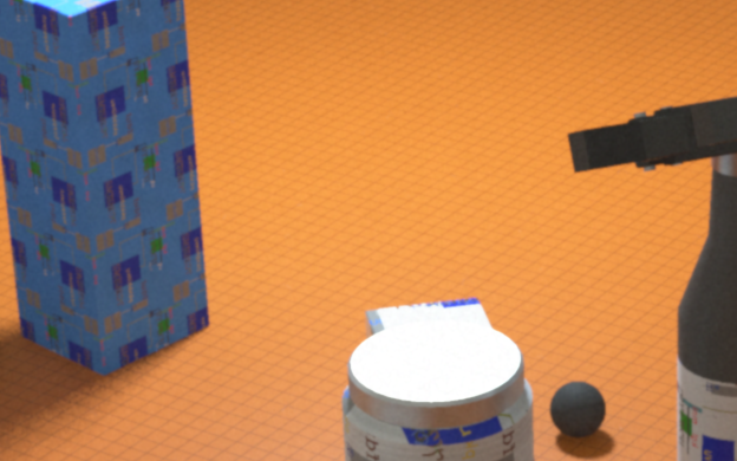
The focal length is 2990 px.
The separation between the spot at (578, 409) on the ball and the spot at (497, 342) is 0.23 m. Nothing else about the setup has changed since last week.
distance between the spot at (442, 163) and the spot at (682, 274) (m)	0.28
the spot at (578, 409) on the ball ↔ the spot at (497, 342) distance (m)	0.23
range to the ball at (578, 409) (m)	2.01
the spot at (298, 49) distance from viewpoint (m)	2.69
